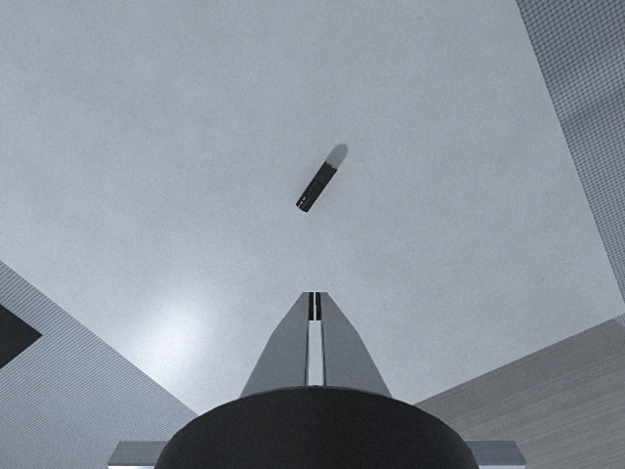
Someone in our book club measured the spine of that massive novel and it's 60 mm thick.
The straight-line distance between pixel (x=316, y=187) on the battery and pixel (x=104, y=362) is 2013 mm.
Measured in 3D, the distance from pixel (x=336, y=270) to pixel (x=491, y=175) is 231 mm.
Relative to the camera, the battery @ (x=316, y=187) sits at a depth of 341 mm.
